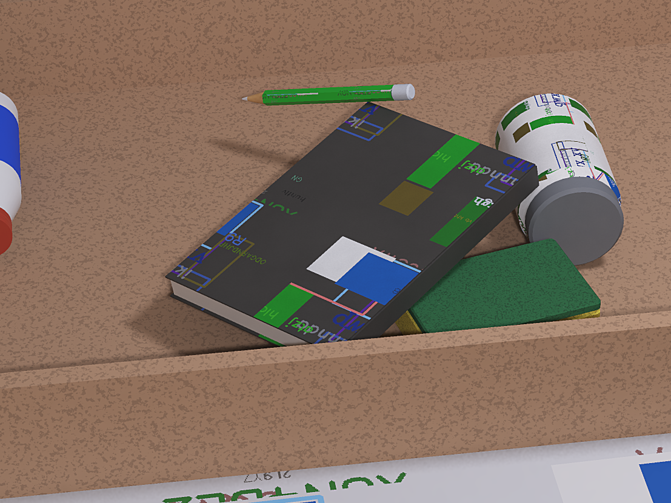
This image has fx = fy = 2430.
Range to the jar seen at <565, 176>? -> approx. 142 cm
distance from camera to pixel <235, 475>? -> approx. 130 cm
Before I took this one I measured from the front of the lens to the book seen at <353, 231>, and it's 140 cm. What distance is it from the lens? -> 140 cm
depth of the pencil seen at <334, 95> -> approx. 150 cm
